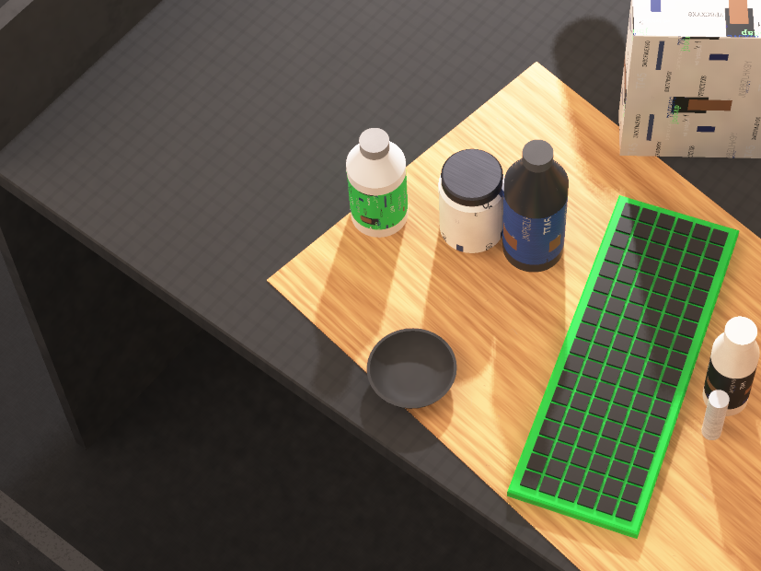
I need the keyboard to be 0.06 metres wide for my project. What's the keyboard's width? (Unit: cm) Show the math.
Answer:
Distance from the camera ≈ 190.4 cm
Endpoints: (563, 343), (687, 384)
Size in pixels = √((687 − 563)² + (384 − 343)²) = 131 px
Focal length ≈ 1920 px
True size = distance from the camera × size in pixels ÷ focal length = 190.4 × 131 ÷ 1920 = 13.0 cm
